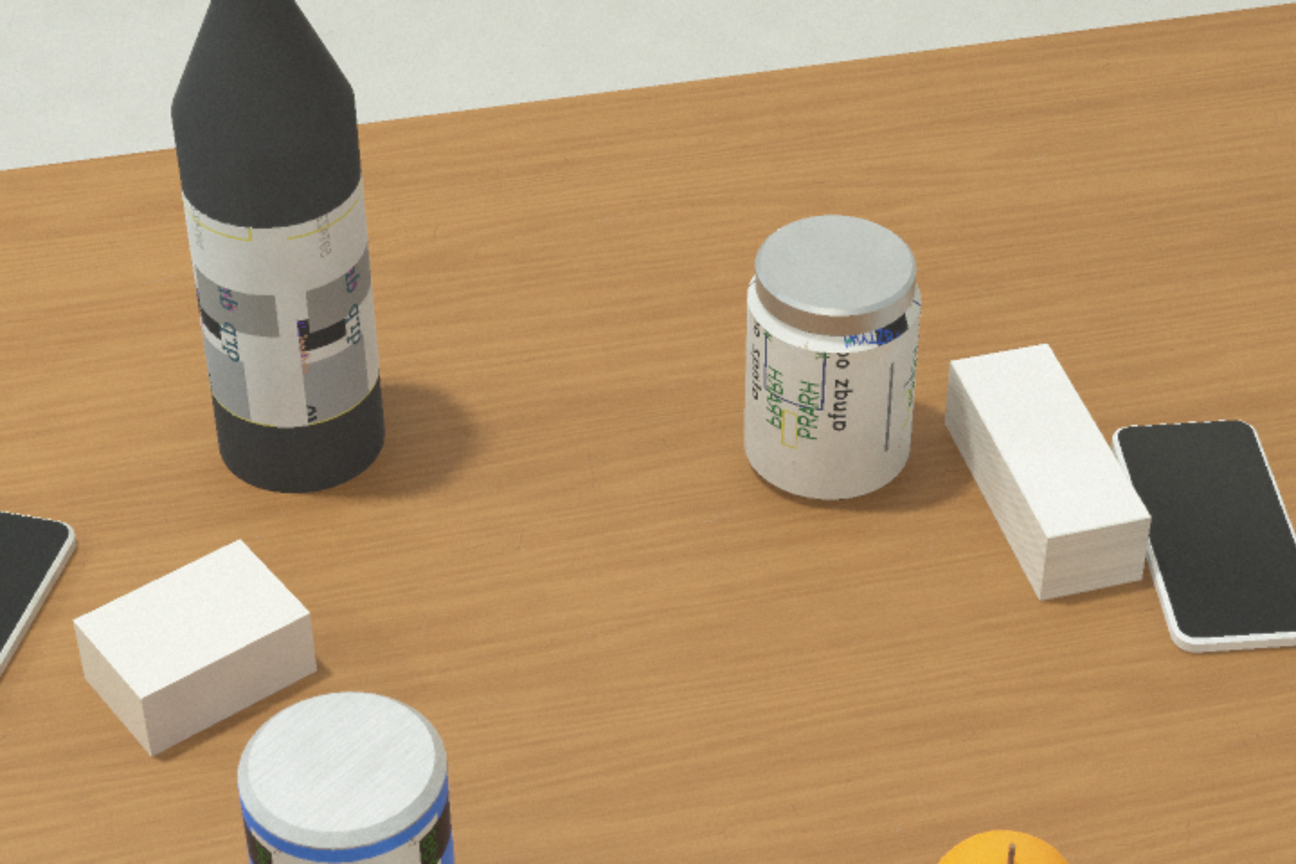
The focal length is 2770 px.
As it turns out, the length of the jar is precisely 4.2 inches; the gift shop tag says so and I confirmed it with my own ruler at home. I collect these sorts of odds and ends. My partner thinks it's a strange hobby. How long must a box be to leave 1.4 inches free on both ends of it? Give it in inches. It works out to 7 inches.
